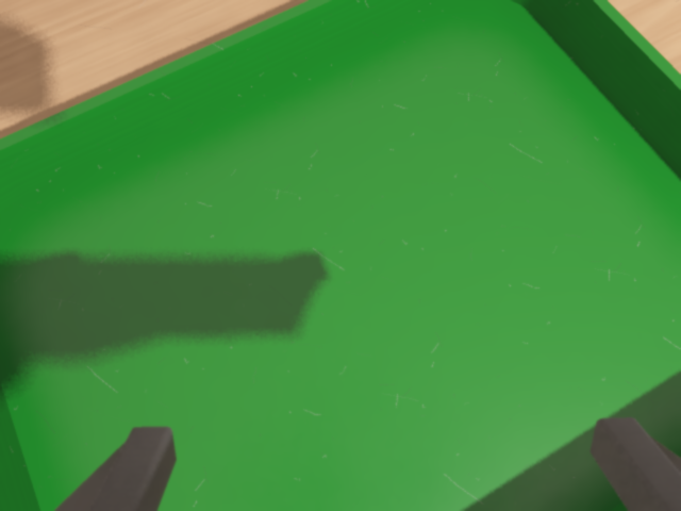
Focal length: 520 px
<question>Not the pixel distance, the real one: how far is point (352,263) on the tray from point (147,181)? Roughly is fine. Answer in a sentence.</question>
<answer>Measured in 3D, the distance from point (352,263) on the tray to point (147,181) is 10 cm.</answer>
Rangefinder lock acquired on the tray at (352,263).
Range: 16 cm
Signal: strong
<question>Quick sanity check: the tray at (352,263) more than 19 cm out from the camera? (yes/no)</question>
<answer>No</answer>
